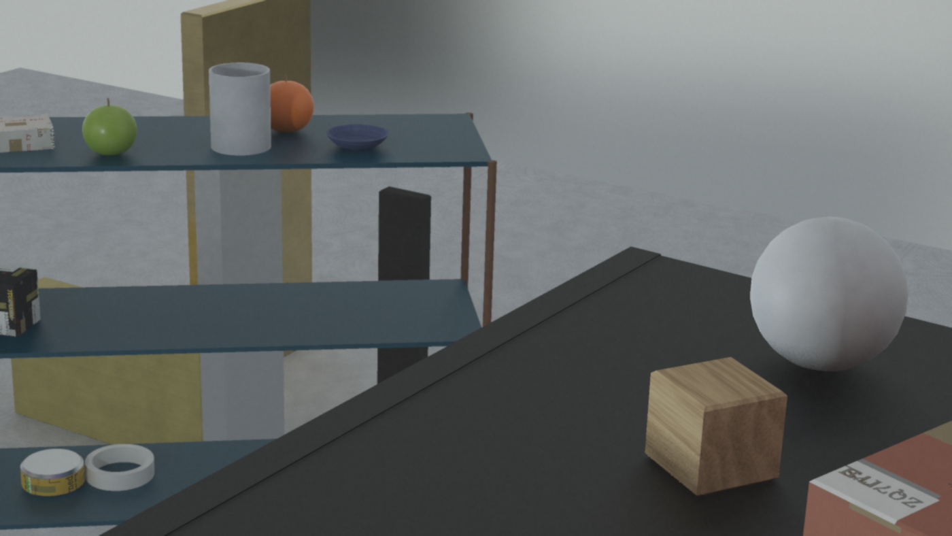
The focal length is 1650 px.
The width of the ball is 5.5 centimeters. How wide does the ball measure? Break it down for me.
Physical span ≈ 5.5 cm (given)
Answer: 5.5 cm
